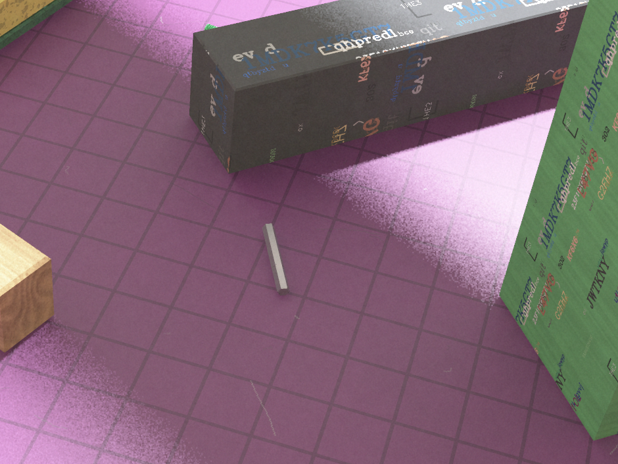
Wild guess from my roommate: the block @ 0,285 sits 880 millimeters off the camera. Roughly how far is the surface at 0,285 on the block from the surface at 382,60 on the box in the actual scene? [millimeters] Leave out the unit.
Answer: 189
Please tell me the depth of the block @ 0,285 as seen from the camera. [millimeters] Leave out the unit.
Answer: 441
